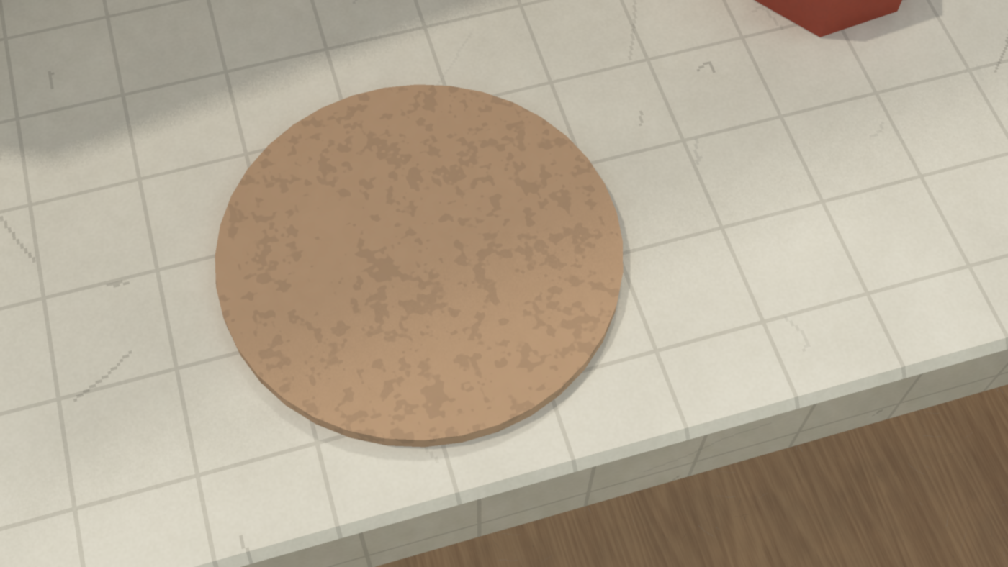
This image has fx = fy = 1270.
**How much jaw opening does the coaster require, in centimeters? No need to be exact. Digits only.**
9

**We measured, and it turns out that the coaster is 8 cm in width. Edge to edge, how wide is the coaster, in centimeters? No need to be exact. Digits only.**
8

